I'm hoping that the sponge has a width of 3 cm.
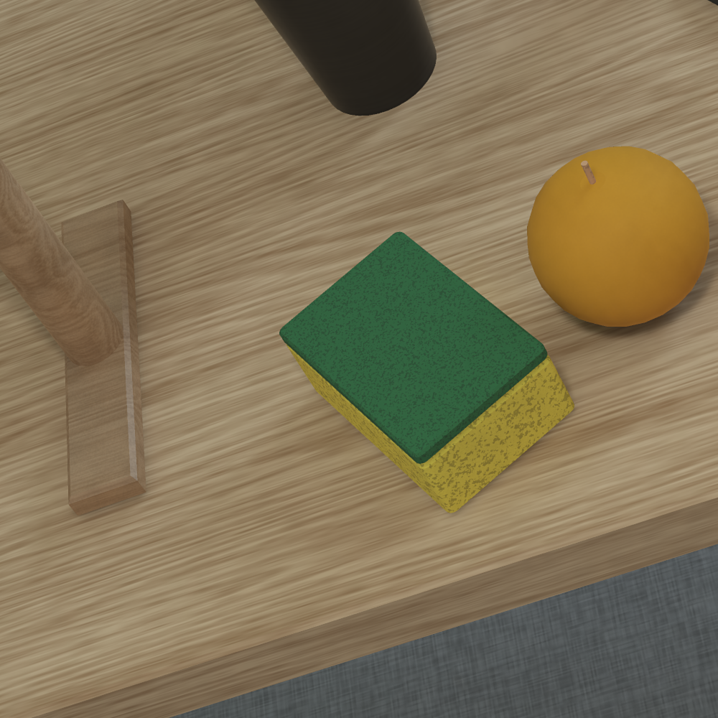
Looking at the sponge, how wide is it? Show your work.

Depth ≈ 87.5 cm
Edges: (364, 436), (489, 301)
Span in pixels = sqrt((489 - 364)^2 + (436 - 301)^2) = 184 px
Focal length ≈ 2350 px
Actual span = depth * span in pixels / focal length = 87.5 * 184 / 2350 = 6.9 cm
